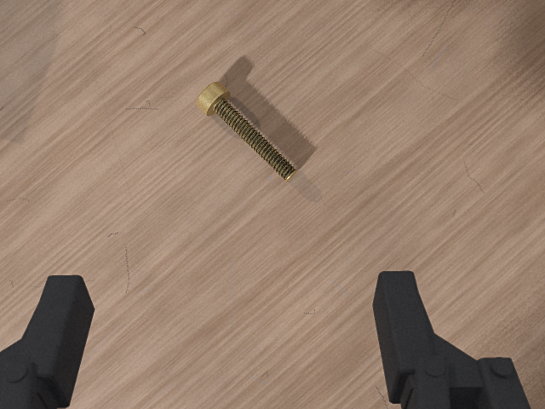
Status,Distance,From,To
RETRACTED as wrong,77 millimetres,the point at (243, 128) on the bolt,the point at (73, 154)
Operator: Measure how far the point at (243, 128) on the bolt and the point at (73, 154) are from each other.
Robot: 84 millimetres.
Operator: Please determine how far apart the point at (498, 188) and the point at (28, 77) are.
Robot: 230 millimetres.
